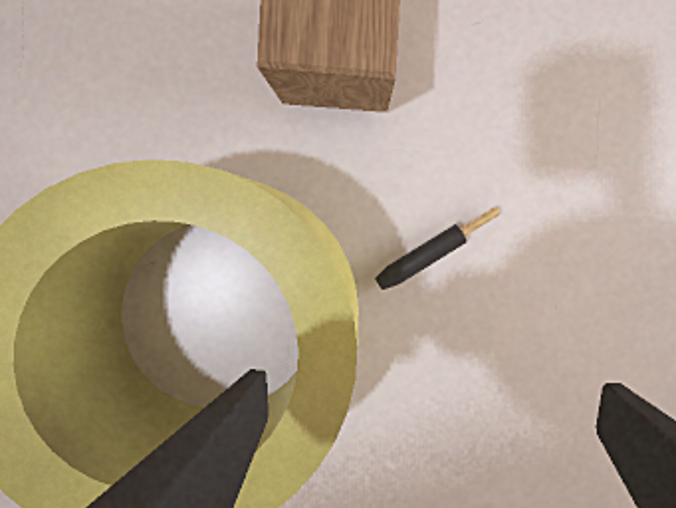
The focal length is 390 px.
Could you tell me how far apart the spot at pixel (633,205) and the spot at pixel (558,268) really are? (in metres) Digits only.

0.043

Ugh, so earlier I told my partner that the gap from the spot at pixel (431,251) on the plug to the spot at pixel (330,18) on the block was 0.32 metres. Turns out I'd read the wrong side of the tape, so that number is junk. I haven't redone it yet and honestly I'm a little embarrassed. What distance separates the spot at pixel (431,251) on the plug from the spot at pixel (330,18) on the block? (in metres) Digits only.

0.087

